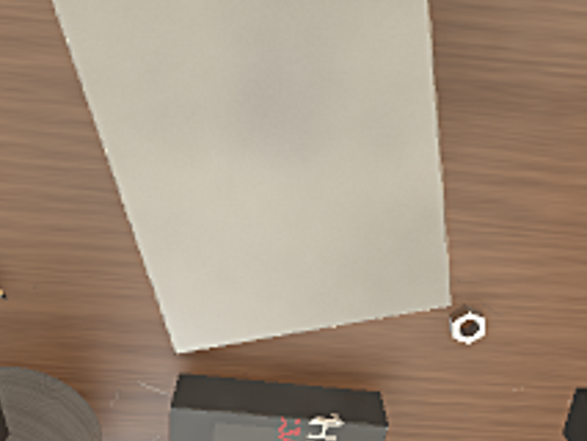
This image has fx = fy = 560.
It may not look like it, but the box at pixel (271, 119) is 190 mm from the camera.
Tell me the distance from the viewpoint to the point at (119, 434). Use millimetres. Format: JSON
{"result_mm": 357}

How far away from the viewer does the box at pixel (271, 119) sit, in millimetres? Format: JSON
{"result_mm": 190}

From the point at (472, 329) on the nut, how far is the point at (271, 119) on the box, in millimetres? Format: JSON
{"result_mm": 204}

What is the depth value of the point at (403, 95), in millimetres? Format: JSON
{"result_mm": 188}

